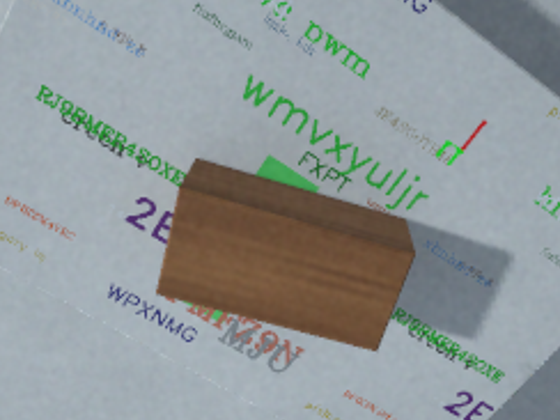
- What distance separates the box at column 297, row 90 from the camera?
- 20.7 centimetres
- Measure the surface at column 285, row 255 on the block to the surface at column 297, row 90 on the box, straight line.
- 4.9 centimetres
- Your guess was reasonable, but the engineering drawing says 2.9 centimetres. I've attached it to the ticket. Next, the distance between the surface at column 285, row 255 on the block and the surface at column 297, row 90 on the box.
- 2.9 centimetres
